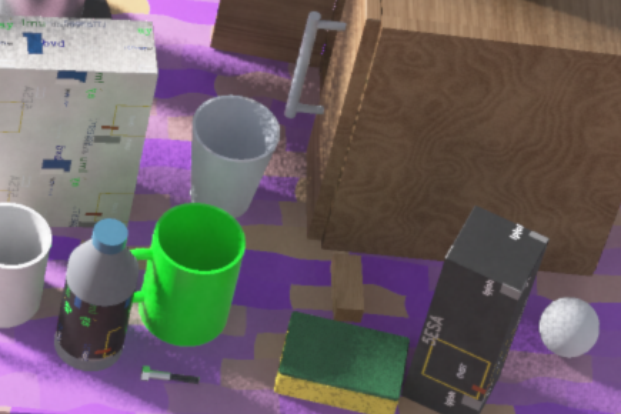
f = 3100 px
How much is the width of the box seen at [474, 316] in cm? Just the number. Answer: 8
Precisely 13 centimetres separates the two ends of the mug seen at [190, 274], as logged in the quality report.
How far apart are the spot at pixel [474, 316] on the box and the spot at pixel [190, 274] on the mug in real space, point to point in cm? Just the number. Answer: 25
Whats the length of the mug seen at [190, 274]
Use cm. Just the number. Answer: 13
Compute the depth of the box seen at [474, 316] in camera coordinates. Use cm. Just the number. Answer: 272
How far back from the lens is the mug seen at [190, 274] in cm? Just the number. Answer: 274
